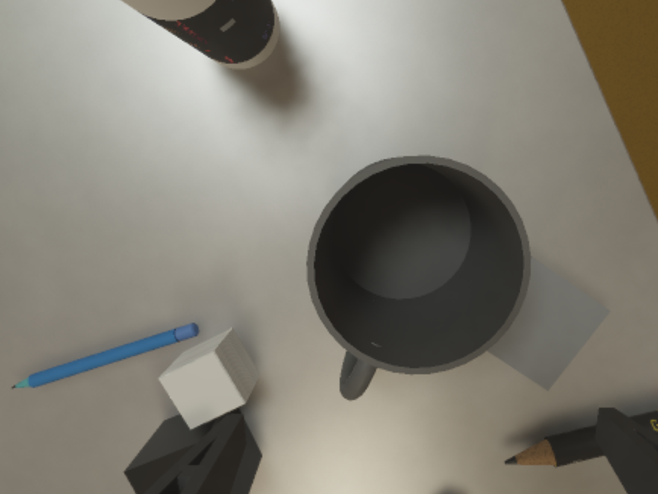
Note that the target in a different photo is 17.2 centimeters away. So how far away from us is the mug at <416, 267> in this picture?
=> 27.1 centimeters
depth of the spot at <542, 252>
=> 26.6 centimeters
